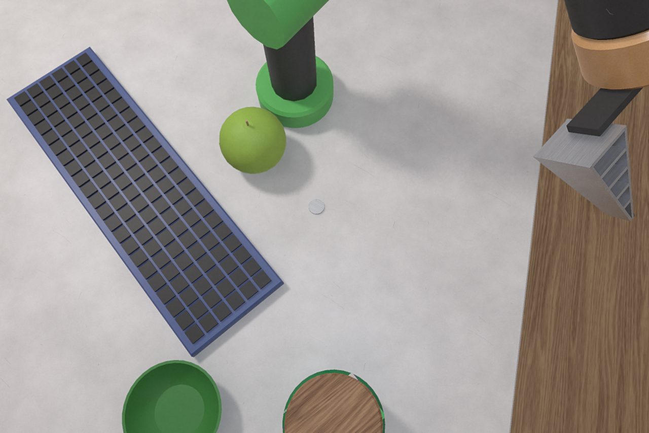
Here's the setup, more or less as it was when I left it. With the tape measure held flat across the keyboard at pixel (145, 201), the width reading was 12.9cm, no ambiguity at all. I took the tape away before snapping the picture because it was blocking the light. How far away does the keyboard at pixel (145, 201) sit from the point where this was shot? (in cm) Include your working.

Actual size ≈ 12.9 cm, as given
Edge pixels: (99, 228), (183, 160)
Size in the image = √((183 − 99)² + (228 − 160)²) = 108 px
Focal length ≈ 500 px
Distance = focal length × actual size / size in the image = 500 × 12.9 / 108 = 59.7 cm
